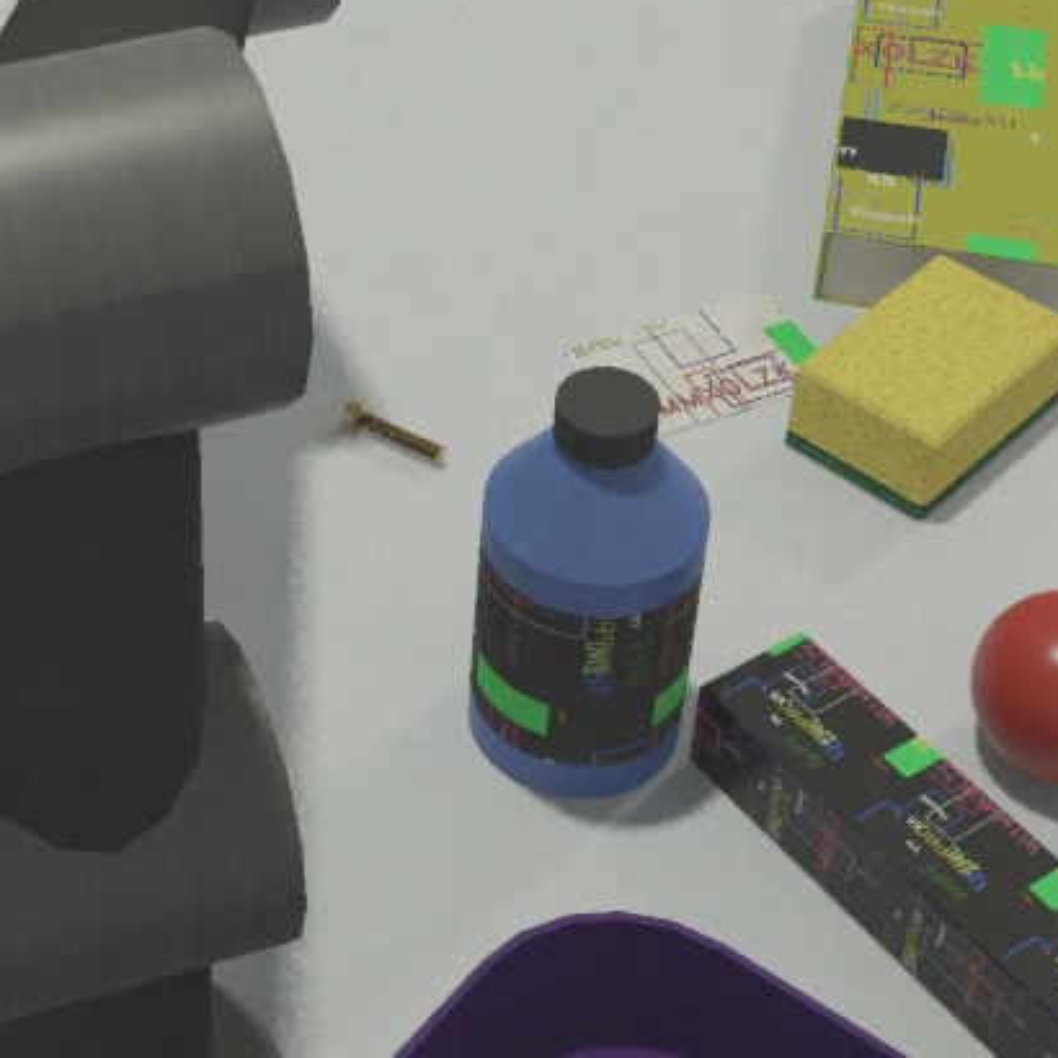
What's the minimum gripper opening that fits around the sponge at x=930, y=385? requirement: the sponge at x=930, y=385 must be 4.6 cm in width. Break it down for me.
Distance from the camera: about 95.4 cm
Opposite edges: (867, 312), (992, 456)
Span in pixels = sqrt((992 - 867)^2 + (456 - 312)^2) = 191 px
Focal length: about 2760 px
Real span = distance from the camera * span in pixels / focal length = 95.4 * 191 / 2760 = 6.6 cm
